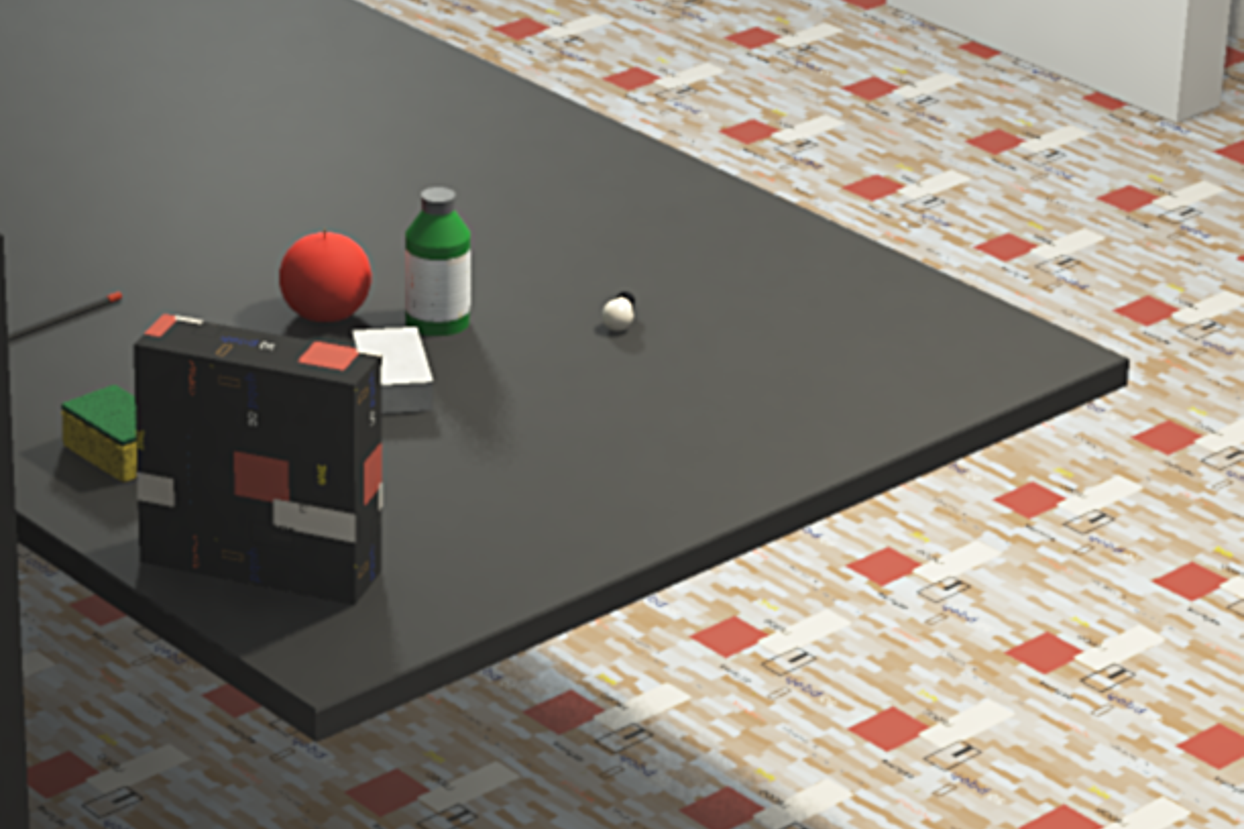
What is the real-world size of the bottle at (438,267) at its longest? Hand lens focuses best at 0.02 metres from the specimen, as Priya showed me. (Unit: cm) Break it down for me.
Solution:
Distance ~ 355.0 cm
Endpoints: (437, 188), (437, 335)
Apparent span = 335 - 188 = 147 px
Focal length ~ 4020 px
Actual span = distance * apparent span / focal length = 355.0 * 147 / 4020 = 13.0 cm
